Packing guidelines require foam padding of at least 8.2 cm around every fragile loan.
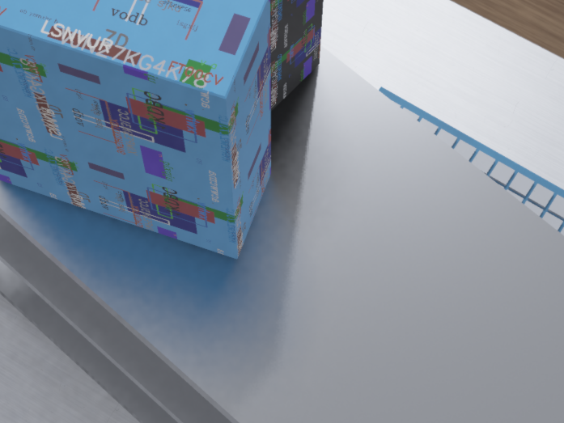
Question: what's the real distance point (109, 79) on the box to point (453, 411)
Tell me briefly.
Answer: Estimated: 27.3 cm.

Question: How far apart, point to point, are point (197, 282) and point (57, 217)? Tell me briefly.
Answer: It comes to 9.3 cm.

